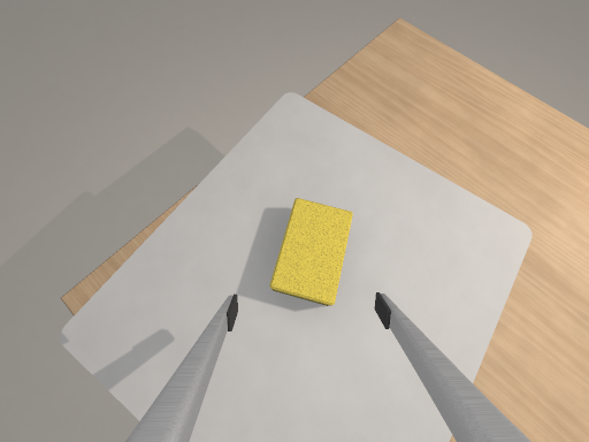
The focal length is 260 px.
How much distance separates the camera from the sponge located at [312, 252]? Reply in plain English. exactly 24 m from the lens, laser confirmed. That 24 m doesn't fit this picture. I'd estimate 24.3 cm.
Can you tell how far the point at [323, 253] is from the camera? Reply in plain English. The point at [323, 253] sits about 24.3 cm away.
